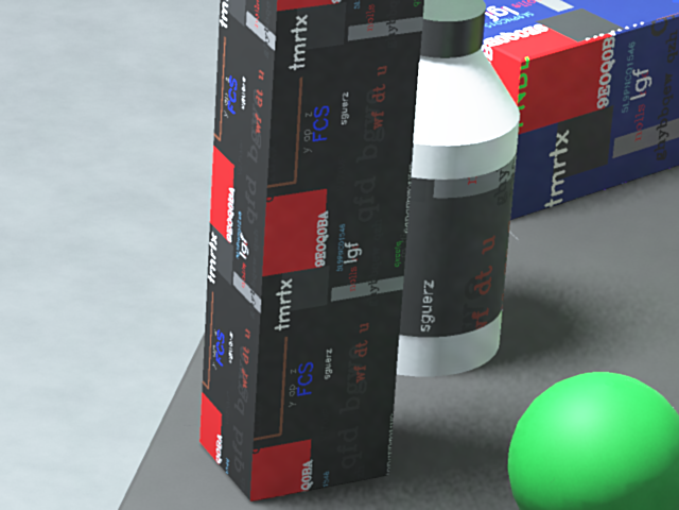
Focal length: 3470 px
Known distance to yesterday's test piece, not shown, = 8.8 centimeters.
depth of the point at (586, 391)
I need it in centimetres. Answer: 104.7 cm
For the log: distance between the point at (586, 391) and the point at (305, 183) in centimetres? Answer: 10.6 cm
